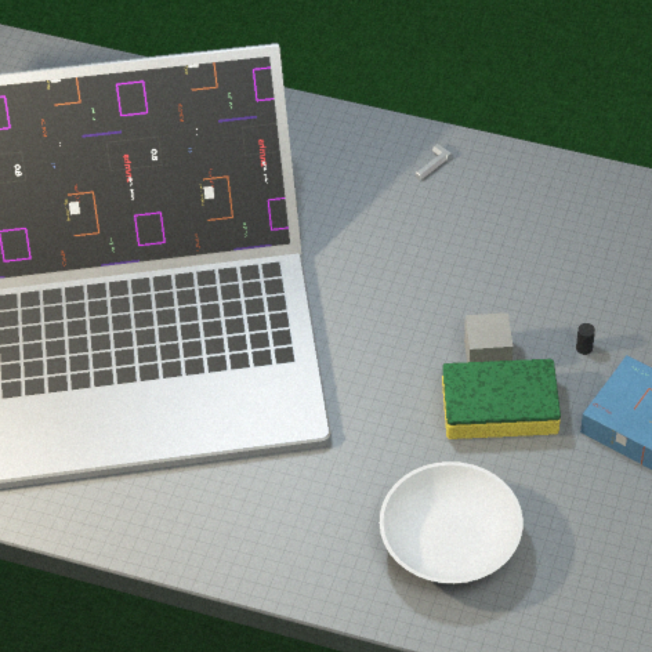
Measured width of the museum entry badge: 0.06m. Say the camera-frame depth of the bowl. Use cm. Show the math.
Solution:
Real span ≈ 11.1 cm
Edges: (380, 522), (521, 522)
Apparent span = 521 − 380 = 141 px
Focal length ≈ 1950 px
Distance from the camera = focal length × real span ÷ apparent span = 1950 × 11.1 ÷ 141 = 153.5 cm
